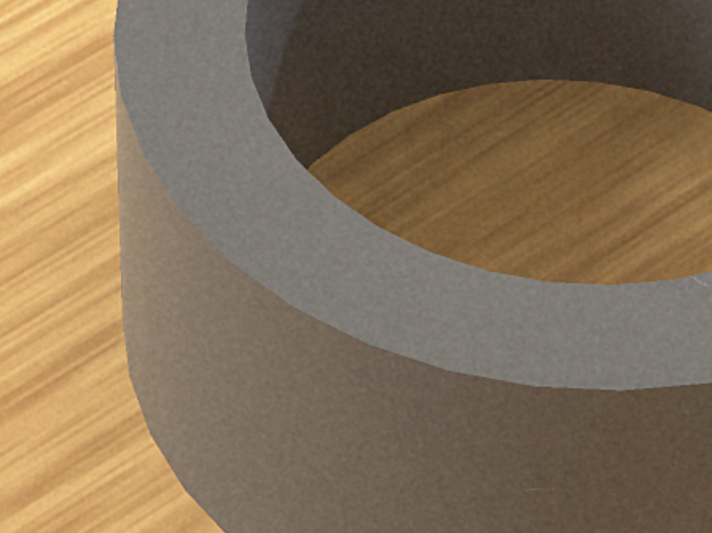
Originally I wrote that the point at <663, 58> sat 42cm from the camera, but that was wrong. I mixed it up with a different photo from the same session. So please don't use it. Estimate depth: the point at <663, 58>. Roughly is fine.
Approximately 58cm.

